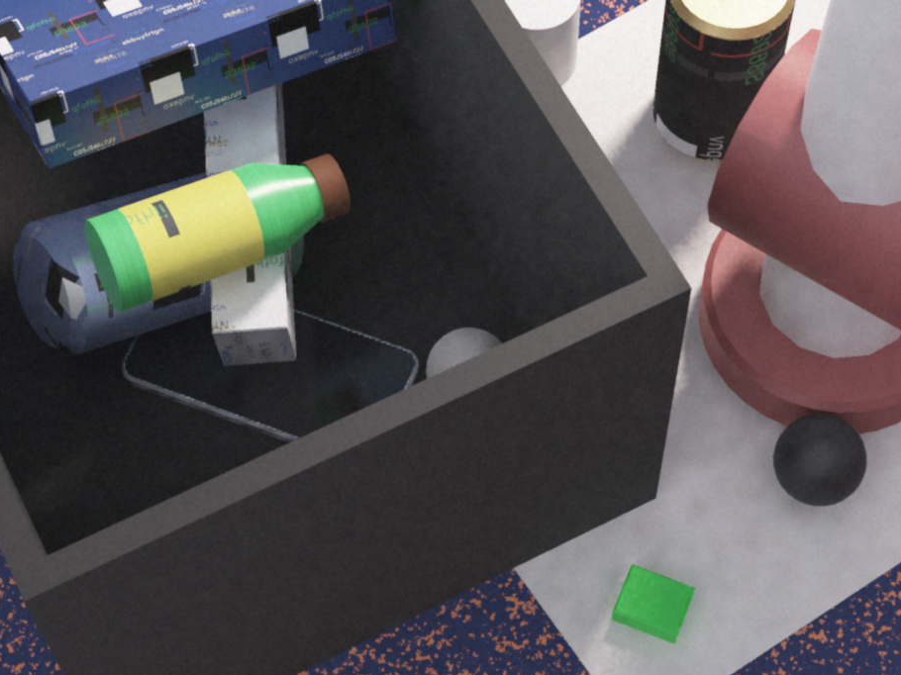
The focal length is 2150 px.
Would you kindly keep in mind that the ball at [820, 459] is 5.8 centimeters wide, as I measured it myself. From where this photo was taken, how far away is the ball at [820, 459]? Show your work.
Physical span ≈ 5.8 cm (your figure)
Opposite edges: (773, 460), (866, 460)
Span in the image = 866 - 773 = 93 px
Distance = focal length · physical span / span in the image = 2150 · 5.8 / 93 = 134.1 cm
